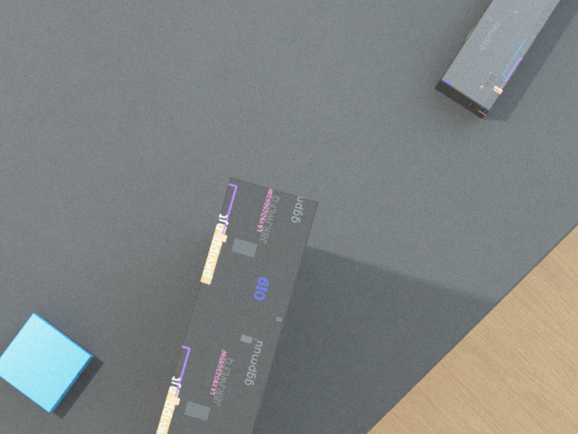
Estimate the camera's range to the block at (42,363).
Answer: 120.9 centimetres
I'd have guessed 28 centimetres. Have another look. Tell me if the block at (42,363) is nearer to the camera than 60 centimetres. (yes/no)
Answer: no
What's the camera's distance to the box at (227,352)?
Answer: 94.7 centimetres
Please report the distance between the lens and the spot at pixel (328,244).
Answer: 125.2 centimetres
